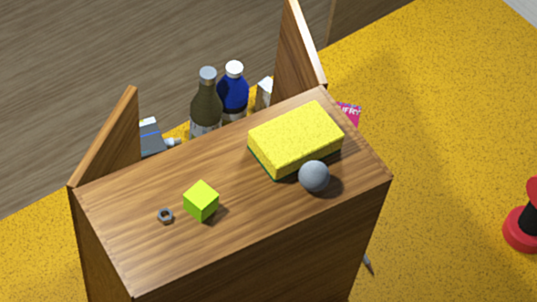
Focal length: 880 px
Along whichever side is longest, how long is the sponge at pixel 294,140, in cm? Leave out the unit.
12.1
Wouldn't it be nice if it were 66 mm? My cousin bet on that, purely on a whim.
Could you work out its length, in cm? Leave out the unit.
12.1
